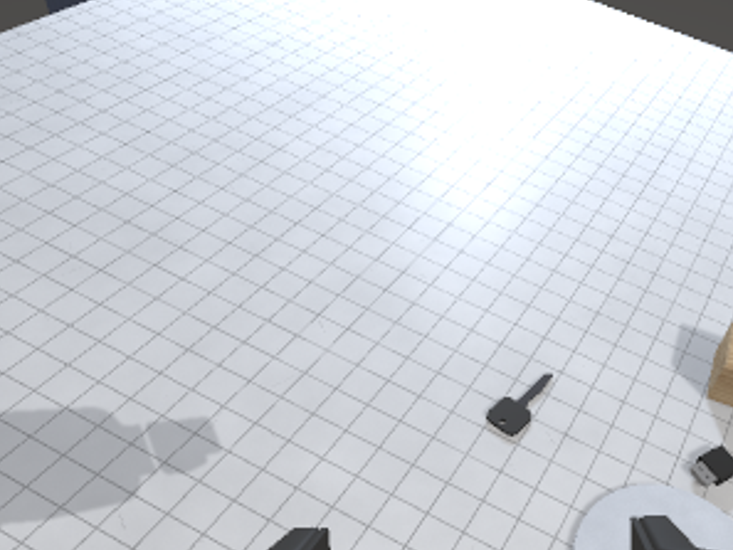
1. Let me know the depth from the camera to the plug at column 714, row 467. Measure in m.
0.361
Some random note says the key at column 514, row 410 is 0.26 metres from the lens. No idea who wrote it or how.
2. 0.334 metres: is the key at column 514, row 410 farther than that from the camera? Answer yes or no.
yes
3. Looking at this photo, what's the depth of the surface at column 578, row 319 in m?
0.461
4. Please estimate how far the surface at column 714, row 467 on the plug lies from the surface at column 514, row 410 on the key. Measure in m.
0.121
